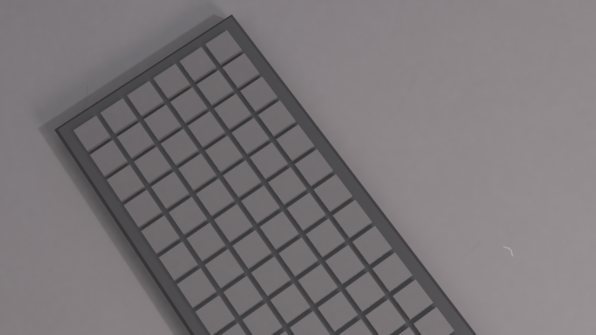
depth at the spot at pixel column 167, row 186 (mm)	525
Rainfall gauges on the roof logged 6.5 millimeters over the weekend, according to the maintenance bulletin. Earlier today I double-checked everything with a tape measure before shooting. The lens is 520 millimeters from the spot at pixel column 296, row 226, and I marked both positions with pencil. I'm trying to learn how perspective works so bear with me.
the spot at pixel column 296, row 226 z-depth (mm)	520
